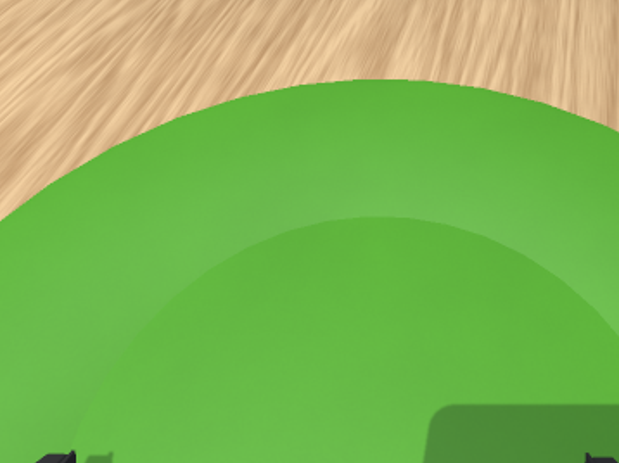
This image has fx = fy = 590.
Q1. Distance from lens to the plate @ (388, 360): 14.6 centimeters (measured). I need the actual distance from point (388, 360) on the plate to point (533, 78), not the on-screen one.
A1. Roughly 12.5 centimeters.

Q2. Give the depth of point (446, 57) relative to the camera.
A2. Roughly 21.9 centimeters.

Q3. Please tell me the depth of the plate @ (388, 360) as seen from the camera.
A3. 14.6 centimeters.

